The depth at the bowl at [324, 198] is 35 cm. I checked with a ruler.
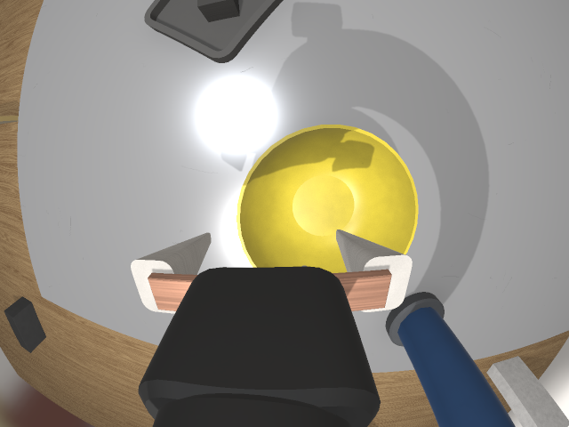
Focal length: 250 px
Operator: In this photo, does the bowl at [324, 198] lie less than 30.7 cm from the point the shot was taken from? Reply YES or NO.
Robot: NO
